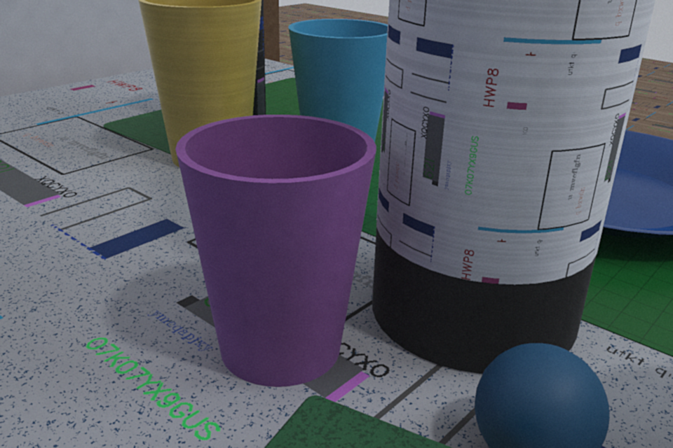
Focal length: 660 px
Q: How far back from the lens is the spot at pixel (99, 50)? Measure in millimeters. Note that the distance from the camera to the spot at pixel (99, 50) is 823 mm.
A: 823 mm
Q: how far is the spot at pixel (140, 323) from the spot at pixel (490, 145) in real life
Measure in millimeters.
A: ~186 mm
